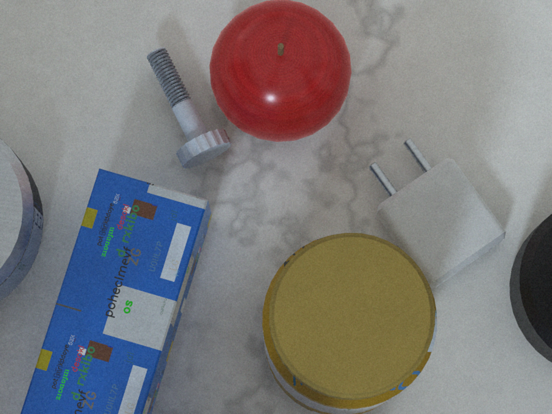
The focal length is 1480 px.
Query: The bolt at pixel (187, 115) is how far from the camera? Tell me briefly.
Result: Around 65.2 centimeters.
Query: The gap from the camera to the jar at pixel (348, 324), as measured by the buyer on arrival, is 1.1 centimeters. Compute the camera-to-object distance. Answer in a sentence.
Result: That 1.1 centimeters doesn't fit this picture. I'd estimate 53.9 centimeters.
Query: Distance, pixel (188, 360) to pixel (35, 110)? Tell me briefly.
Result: Roughly 13.3 centimeters.
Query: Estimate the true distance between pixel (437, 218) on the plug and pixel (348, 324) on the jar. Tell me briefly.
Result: Approximately 12.1 centimeters.
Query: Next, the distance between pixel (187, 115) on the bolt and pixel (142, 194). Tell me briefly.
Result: 4.9 centimeters
